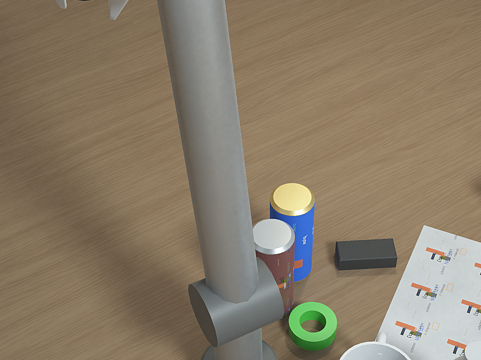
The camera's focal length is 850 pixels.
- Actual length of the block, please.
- 3 inches
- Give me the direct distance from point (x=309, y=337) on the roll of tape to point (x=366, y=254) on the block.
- 5.7 inches
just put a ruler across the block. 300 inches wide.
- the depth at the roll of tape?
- 39.4 inches
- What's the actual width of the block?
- 300 inches can't be right. It looks like about 1.5 inches.
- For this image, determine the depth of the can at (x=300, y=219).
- 39.1 inches
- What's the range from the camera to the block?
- 42.5 inches
